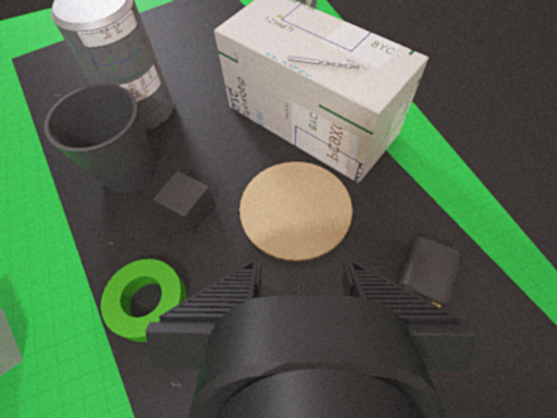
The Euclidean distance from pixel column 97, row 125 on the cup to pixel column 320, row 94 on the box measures 20.6 centimeters.
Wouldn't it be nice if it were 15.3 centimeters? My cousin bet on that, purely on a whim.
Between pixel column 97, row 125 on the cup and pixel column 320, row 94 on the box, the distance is 20.6 centimeters.
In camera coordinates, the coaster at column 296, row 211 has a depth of 31.9 centimeters.
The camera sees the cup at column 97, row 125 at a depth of 32.7 centimeters.
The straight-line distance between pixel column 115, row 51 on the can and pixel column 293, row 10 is 15.8 centimeters.
